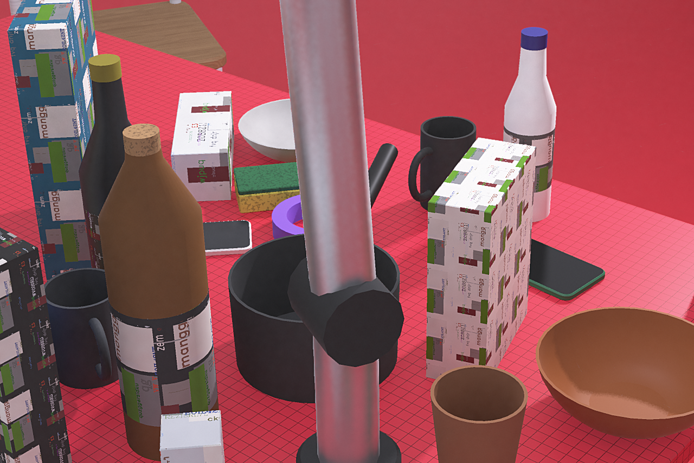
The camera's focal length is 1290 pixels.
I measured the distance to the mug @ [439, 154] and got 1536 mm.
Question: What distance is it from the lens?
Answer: 1536 mm

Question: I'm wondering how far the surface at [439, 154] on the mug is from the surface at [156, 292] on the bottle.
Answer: 542 mm

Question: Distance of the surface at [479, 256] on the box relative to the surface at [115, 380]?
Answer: 387 mm

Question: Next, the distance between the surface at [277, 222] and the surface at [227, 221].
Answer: 72 mm

